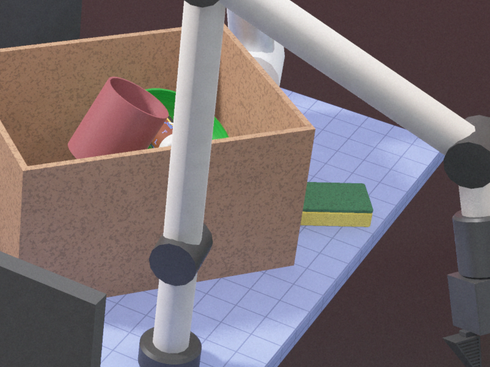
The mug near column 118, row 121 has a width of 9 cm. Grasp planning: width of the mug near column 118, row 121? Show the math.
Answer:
Physical span = 9.0 cm (from the question)
So the width is 9.0 cm.
